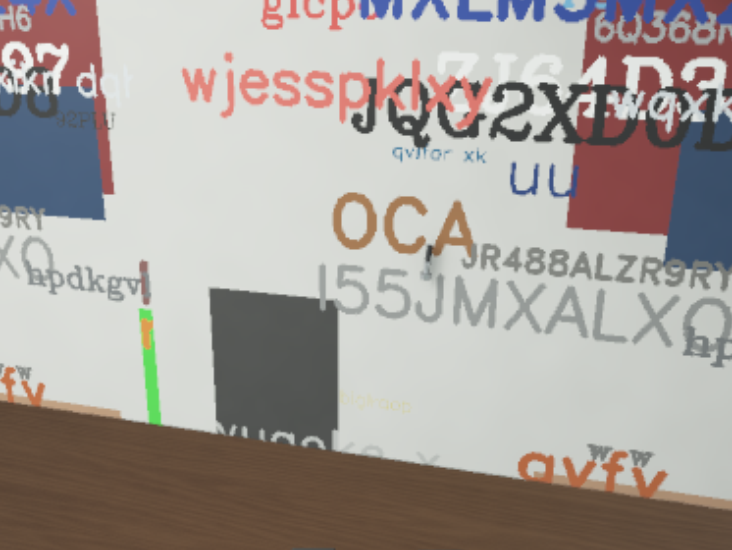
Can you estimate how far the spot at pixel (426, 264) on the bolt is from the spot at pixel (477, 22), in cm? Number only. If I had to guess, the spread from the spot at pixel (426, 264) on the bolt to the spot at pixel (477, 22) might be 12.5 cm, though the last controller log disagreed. 10.8
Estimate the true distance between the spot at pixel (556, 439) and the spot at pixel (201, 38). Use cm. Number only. 25.5
